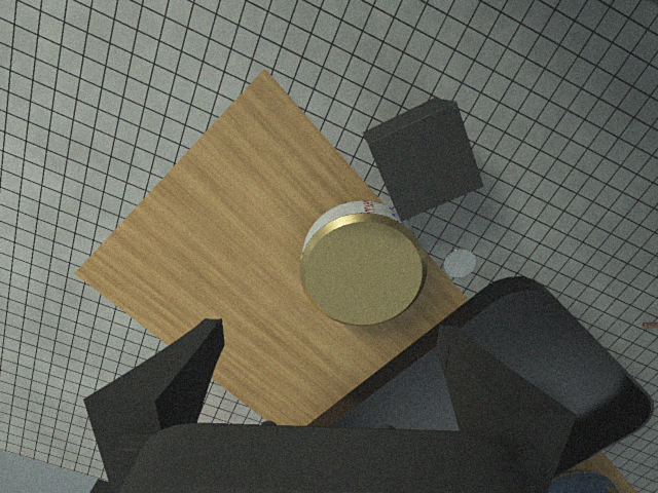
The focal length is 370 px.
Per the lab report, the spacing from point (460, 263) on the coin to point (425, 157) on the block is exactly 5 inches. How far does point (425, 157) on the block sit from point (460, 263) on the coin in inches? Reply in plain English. According to the information above, 5 inches.
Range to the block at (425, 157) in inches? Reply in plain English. 9 inches from the camera.
